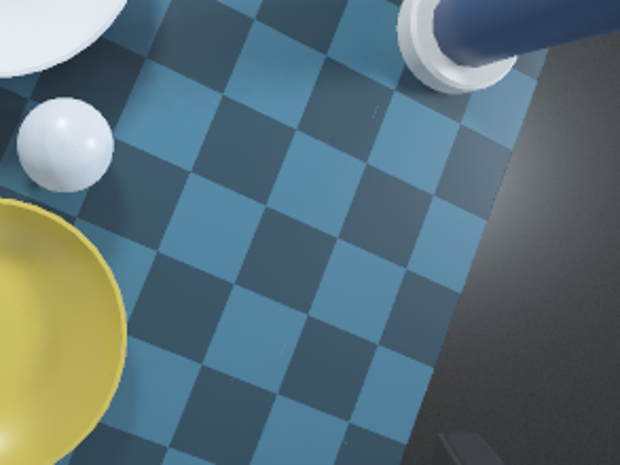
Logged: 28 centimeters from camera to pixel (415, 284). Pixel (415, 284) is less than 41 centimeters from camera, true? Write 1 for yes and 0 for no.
1
